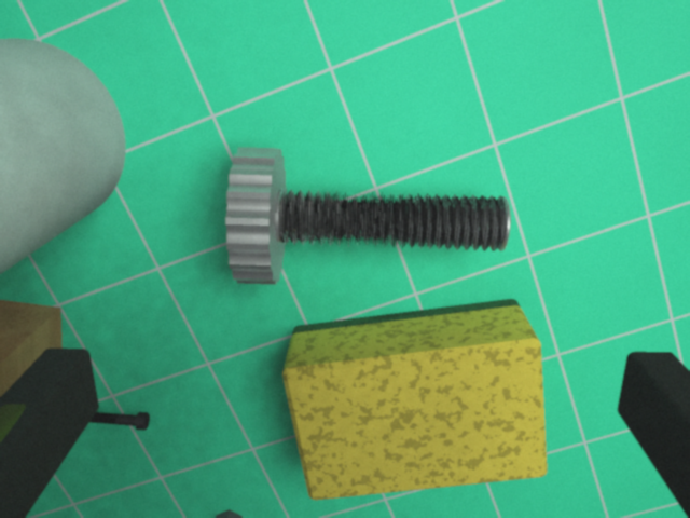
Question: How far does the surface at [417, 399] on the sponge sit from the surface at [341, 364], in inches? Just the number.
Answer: 1.2

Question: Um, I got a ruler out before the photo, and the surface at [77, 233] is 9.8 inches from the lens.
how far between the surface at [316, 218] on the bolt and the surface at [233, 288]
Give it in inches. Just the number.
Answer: 2.5

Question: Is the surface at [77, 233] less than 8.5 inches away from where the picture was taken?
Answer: No.

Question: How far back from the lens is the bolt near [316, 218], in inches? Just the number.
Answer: 8.3

